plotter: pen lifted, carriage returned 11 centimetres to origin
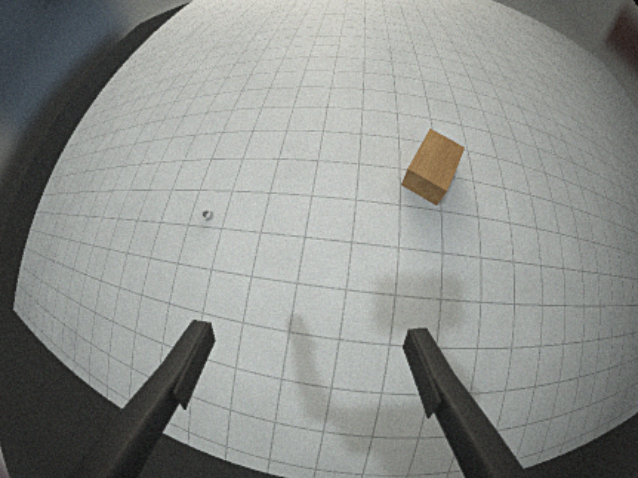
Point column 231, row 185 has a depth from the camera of 22 centimetres.
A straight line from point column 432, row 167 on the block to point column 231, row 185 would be 17.5 centimetres long.
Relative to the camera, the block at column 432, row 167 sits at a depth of 18.1 centimetres.
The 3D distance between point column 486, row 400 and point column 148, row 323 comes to 29.7 centimetres.
